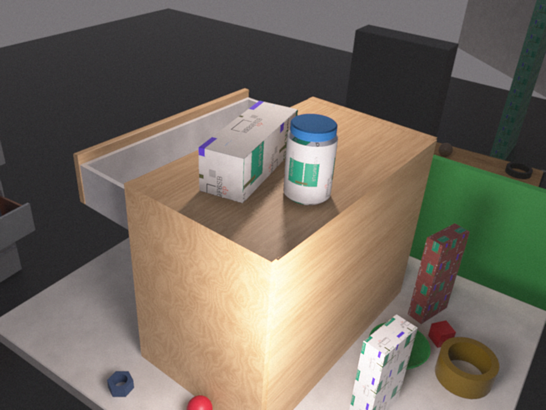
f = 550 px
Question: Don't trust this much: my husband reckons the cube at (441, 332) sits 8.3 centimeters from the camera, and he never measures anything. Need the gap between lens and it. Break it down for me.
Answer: Physical size: about 4.5 cm
Edges: (431, 339), (449, 325)
Size in the image = sqrt((449 - 431)^2 + (339 - 325)^2) = 23 px
Depth = focal length * physical size / size in the image = 550 * 4.5 / 23 = 107.6 cm
